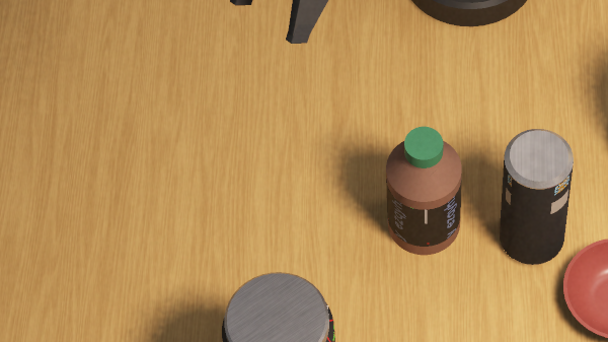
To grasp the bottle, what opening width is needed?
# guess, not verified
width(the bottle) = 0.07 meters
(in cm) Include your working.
Distance from the camera ≈ 161.2 cm
Endpoints: (386, 190), (460, 190)
Size in the image = 460 - 386 = 74 px
Focal length ≈ 2050 px
True size = distance from the camera × size in the image / focal length = 161.2 × 74 / 2050 = 5.8 cm
